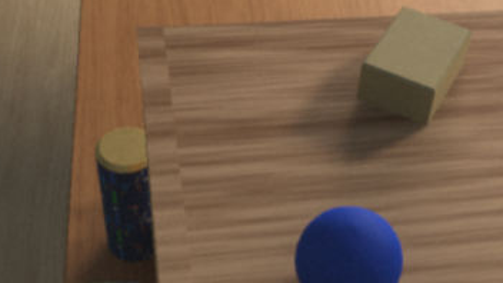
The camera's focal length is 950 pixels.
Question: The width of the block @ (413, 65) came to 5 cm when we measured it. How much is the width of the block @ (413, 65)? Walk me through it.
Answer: Real size ≈ 5.0 cm (as stated)
There's nothing to calculate: the width is 5.0 cm.
